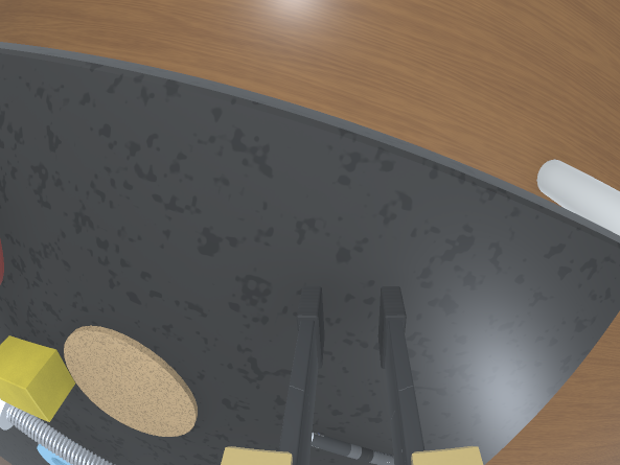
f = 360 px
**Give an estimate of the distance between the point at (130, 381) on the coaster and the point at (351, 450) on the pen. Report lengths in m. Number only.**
0.125

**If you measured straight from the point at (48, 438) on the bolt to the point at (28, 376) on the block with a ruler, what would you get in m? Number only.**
0.103

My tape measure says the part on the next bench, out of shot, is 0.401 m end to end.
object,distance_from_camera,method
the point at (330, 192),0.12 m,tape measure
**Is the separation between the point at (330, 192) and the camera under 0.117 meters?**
No

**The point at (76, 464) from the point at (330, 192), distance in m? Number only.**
0.293

